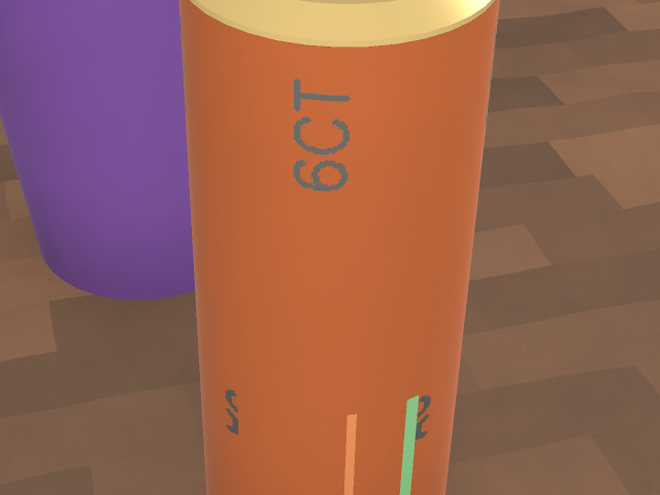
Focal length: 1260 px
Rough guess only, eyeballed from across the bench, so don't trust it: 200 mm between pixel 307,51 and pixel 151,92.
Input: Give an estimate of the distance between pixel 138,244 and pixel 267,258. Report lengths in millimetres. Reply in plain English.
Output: They're about 121 mm apart.
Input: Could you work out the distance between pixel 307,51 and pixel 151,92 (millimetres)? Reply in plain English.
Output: I'd say 115 mm.
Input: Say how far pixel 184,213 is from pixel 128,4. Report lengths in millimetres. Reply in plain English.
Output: They're about 65 mm apart.
